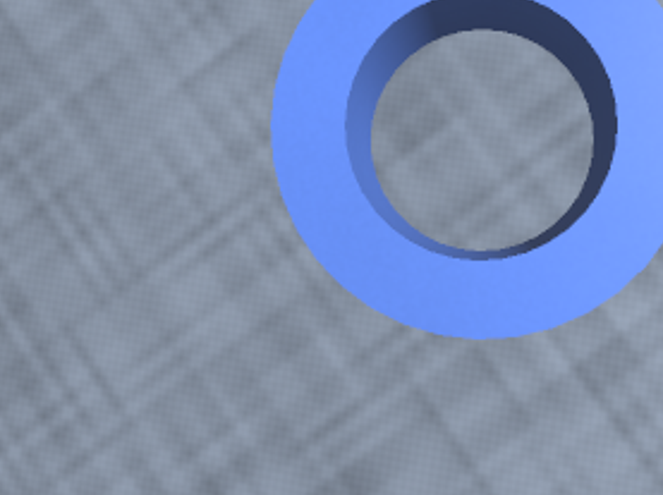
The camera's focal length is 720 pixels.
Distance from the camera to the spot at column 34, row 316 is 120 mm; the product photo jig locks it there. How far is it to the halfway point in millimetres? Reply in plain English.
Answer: Going by the figure you gave, it's 60 mm.
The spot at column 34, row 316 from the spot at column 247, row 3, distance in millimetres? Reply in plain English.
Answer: The straight-line distance between the spot at column 34, row 316 and the spot at column 247, row 3 is 59 mm.
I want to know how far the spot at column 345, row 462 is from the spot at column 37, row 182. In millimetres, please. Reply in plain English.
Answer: In the real scene, the spot at column 345, row 462 and the spot at column 37, row 182 are separated by 65 mm, point to point.
